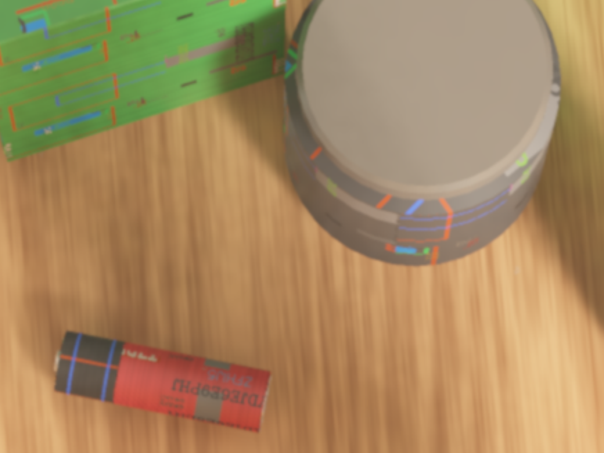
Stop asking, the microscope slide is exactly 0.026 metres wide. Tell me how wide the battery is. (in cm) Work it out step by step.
Distance from the camera ≈ 183.0 cm
Opposite edges: (155, 410), (167, 351)
Span in the image = √((167 − 155)² + (410 − 351)²) = 60 px
Focal length ≈ 5510 px
True span = distance from the camera × span in the image ÷ focal length = 183.0 × 60 ÷ 5510 = 2.0 cm
